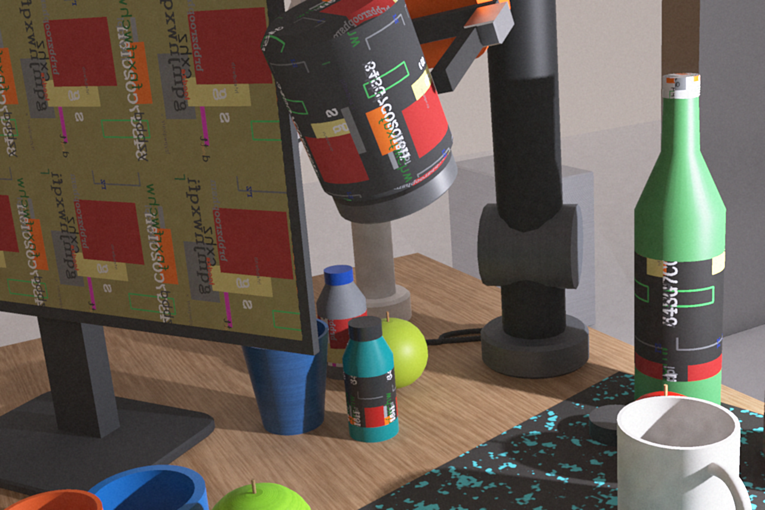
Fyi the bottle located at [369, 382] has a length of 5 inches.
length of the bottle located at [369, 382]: 5 inches.
